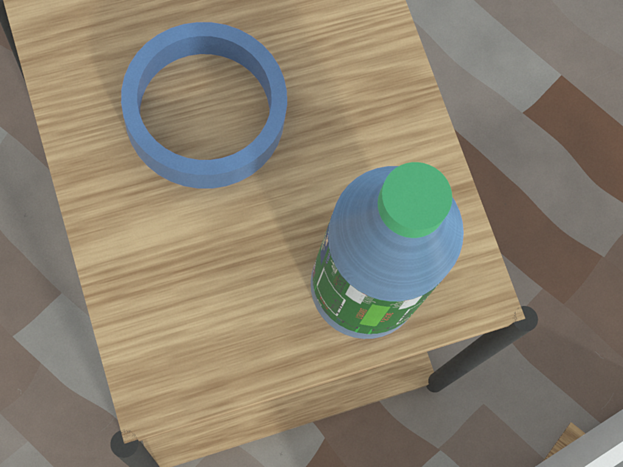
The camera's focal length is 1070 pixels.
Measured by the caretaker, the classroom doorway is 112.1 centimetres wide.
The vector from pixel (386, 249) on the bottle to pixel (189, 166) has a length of 16.4 centimetres.
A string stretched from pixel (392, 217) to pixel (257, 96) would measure 21.2 centimetres.
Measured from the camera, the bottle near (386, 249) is 47.1 centimetres away.
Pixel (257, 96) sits 63.4 centimetres from the camera.
